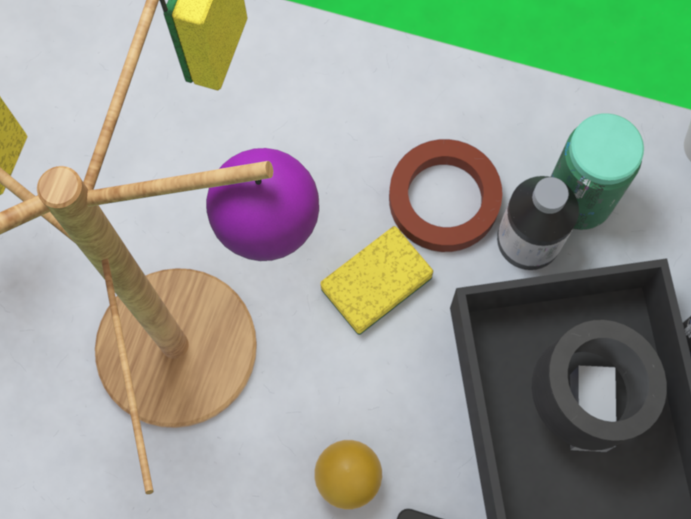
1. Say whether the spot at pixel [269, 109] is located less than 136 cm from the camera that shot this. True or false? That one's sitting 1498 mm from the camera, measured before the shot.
False
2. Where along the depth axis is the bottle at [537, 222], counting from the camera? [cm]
129.8
